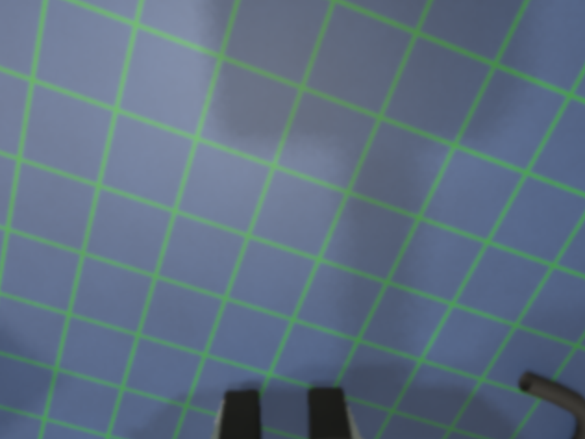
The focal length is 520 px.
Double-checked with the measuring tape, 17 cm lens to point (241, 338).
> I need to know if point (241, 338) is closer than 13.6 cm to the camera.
no
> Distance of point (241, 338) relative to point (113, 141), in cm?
7.3 cm
